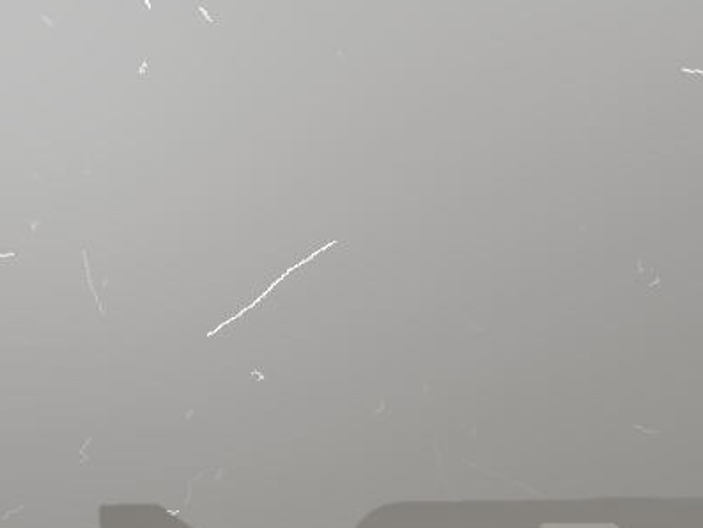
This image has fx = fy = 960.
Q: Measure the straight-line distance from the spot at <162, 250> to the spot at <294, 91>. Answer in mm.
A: 30 mm
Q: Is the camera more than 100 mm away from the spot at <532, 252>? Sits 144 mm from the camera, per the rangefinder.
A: Yep
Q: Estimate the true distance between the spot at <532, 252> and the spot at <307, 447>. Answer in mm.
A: 45 mm
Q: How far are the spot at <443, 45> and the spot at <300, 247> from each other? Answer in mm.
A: 35 mm
